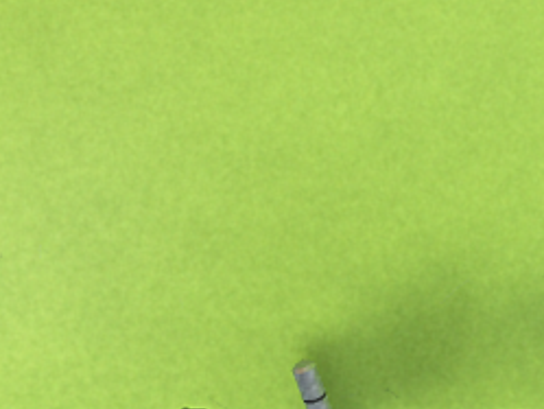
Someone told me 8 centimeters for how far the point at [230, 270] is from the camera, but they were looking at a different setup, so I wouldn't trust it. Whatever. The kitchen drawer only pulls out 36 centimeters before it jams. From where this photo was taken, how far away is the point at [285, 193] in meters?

~0.143 meters

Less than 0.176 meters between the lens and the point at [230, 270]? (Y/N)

Y

